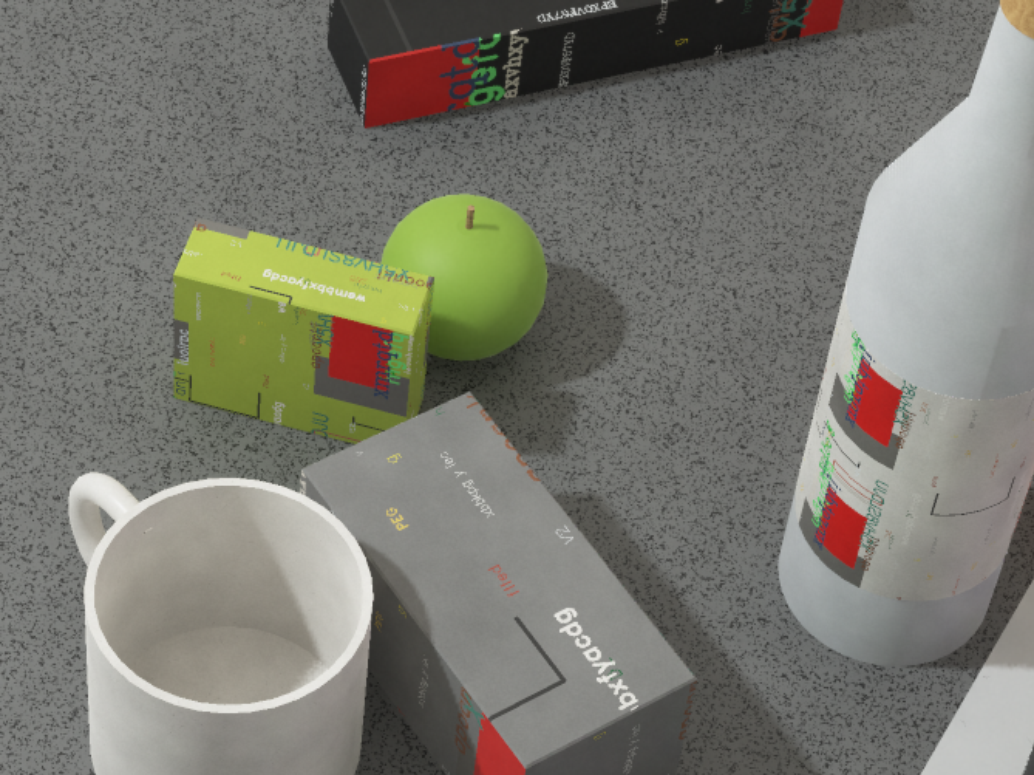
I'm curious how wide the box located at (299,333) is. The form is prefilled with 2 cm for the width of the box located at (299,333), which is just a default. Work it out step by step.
Distance from the camera ≈ 115.3 cm
Edge pixels: (174, 304), (425, 368)
Span in pixels = √((425 − 174)² + (368 − 304)²) = 259 px
Focal length ≈ 3350 px
True span = distance from the camera × span in pixels ÷ focal length = 115.3 × 259 ÷ 3350 = 8.9 cm
